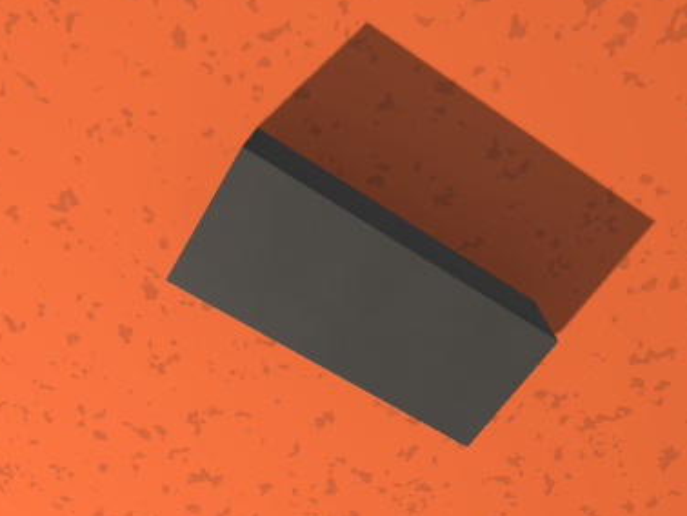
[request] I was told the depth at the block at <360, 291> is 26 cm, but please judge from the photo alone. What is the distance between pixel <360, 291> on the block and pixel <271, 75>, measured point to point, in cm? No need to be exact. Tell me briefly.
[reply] I'd say 7 cm.
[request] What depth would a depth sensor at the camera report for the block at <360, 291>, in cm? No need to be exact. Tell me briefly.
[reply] Approximately 19 cm.
